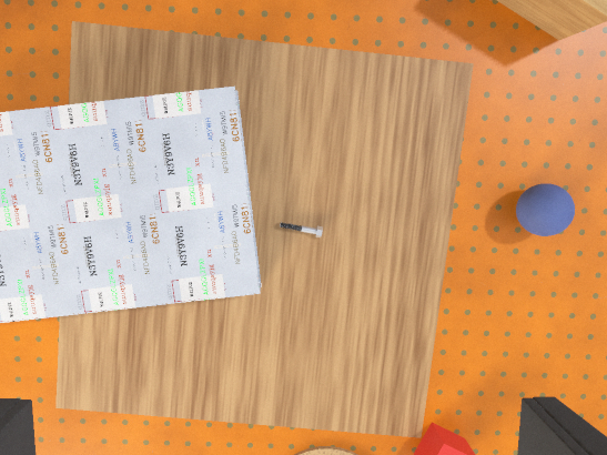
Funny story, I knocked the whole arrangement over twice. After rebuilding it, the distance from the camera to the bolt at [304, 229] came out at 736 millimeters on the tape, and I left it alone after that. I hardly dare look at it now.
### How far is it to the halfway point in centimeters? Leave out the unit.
36.8

